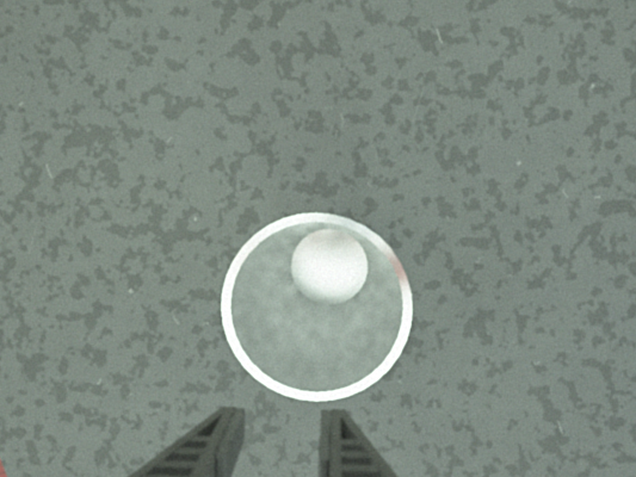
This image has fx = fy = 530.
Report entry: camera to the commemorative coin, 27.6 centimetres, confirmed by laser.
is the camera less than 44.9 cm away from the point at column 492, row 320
Yes.
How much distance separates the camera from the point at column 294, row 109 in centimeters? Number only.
30.2
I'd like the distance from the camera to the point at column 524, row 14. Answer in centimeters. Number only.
28.9
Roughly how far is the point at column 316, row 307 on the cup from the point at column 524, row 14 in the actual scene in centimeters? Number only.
19.7
